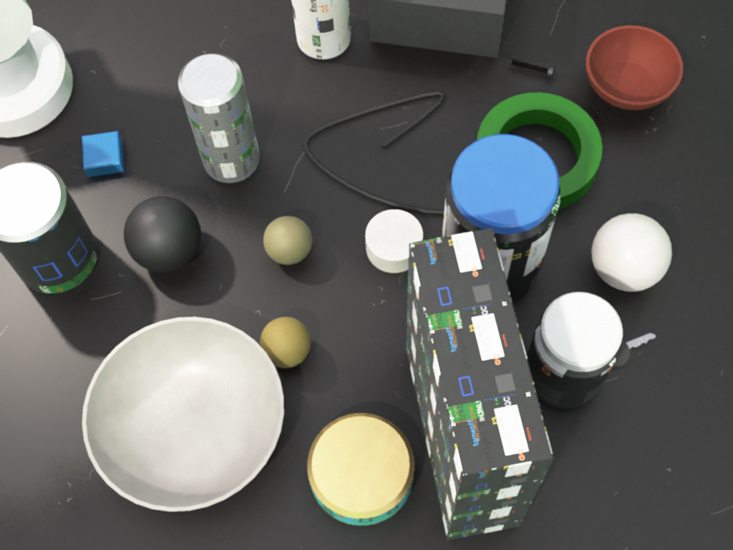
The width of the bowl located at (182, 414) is 16 cm.
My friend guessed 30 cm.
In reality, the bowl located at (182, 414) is 16 cm wide.
